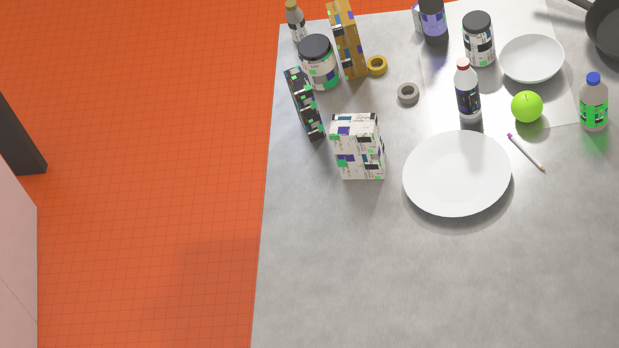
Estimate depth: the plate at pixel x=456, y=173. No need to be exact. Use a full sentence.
The scene depth at the plate at pixel x=456, y=173 is 8 ft.

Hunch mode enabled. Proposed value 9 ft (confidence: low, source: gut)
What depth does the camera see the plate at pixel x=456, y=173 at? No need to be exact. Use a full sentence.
The plate at pixel x=456, y=173 has a depth from the camera of 8 ft.

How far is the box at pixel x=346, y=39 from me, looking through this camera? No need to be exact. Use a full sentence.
Measured from the camera, the box at pixel x=346, y=39 is 9 ft away.

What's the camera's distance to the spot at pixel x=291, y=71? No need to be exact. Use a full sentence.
The distance from the camera to the spot at pixel x=291, y=71 is 9 ft.

